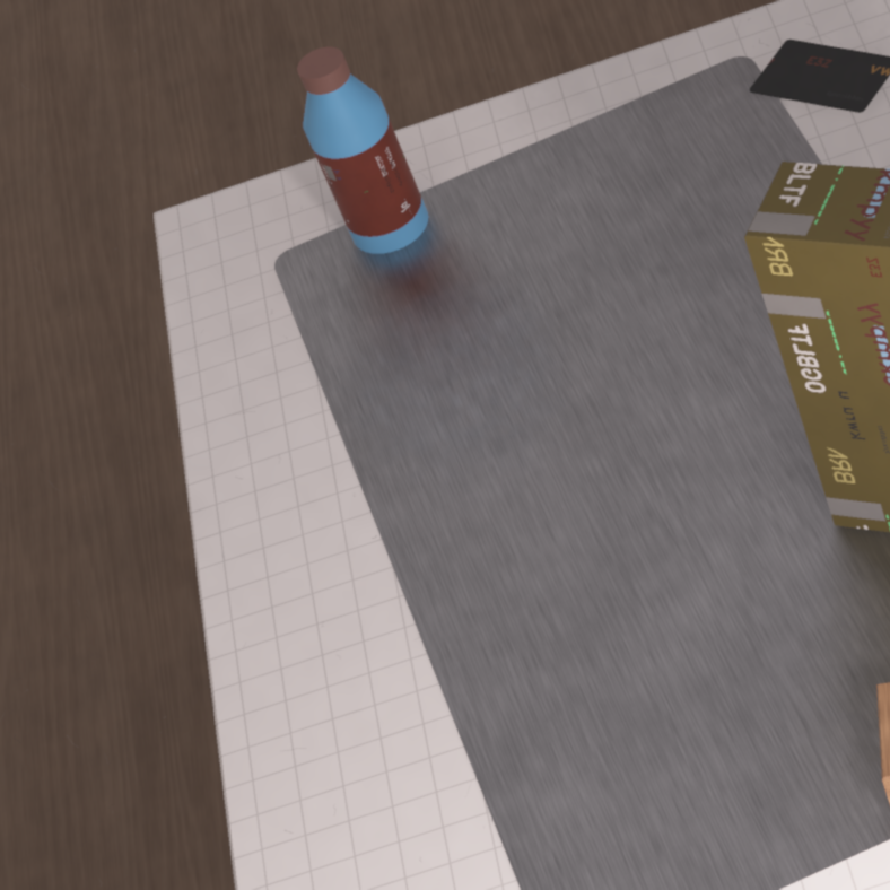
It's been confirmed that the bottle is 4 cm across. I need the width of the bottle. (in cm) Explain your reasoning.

Real size = 4.0 cm (given)
No estimate is needed, so the answer is 4.0 cm.
